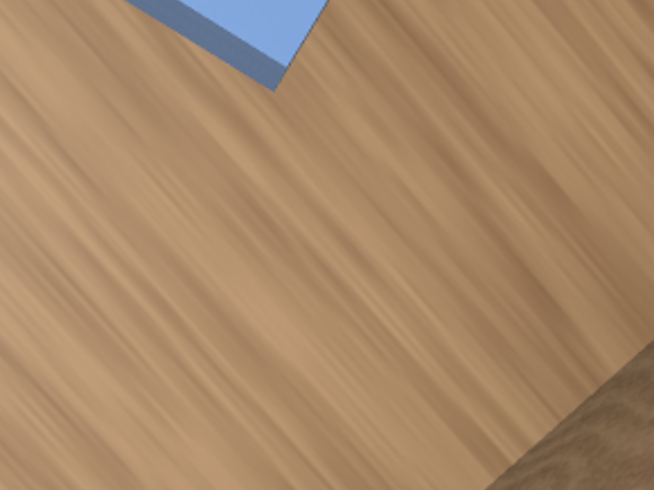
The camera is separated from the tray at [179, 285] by 0.16 m.
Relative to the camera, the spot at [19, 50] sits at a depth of 0.15 m.
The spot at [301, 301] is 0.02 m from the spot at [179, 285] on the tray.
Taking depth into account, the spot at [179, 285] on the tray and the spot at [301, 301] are 0.02 m apart.
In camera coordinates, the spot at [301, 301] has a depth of 0.17 m.
